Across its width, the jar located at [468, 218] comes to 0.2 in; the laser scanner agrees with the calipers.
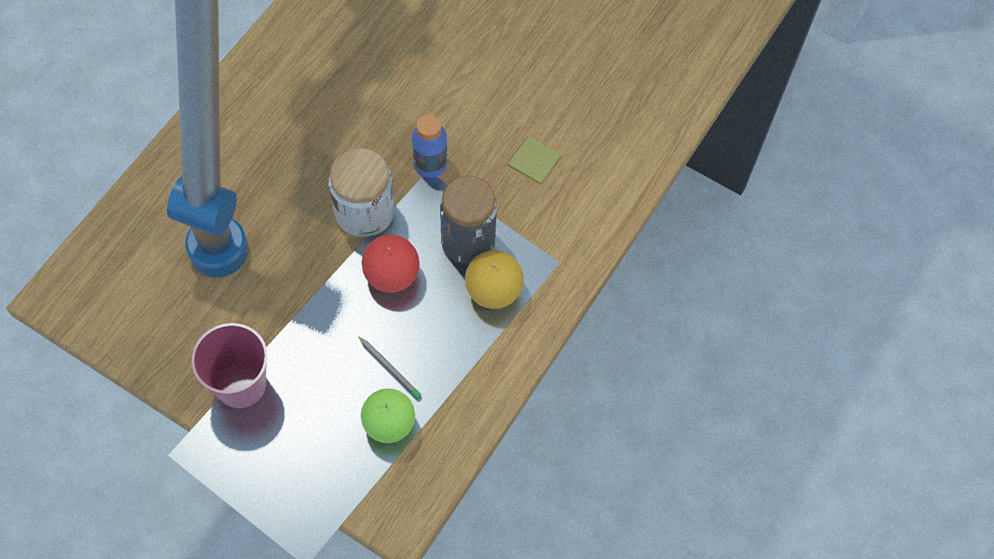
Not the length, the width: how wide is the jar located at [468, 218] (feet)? It looks closer to 0.2 feet, so I'd double-check that 0.2 in.
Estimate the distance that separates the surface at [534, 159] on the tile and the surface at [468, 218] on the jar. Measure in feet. I get 0.7 feet.
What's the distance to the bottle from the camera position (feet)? It's about 5.6 feet away.
